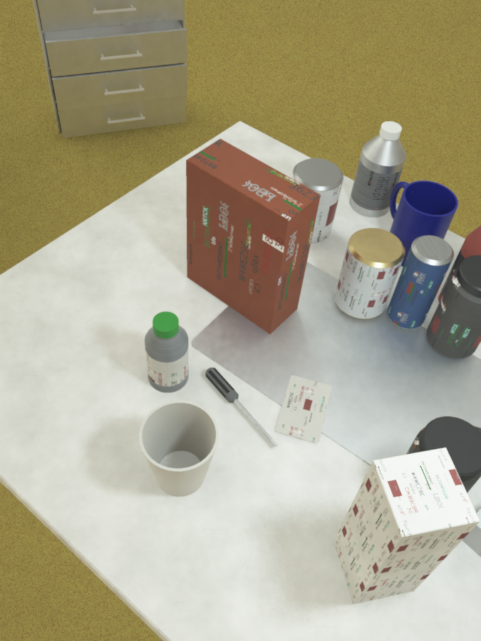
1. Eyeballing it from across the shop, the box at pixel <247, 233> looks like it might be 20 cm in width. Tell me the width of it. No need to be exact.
17 cm
